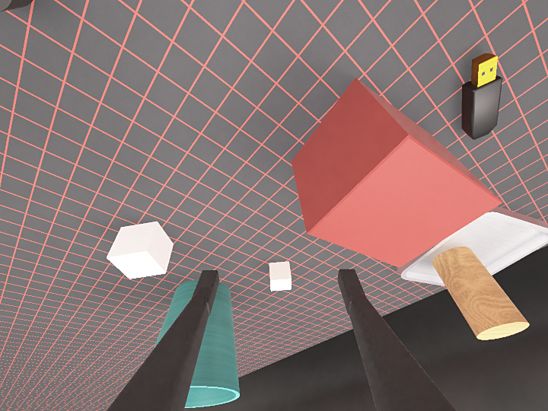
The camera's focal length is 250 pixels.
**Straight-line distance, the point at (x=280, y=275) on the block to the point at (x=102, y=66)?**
0.189 m

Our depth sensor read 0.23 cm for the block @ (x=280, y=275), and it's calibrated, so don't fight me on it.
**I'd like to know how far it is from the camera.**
That 0.23 cm doesn't fit this picture. I'd estimate 0.228 m.

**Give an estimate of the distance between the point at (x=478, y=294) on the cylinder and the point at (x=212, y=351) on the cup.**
0.221 m

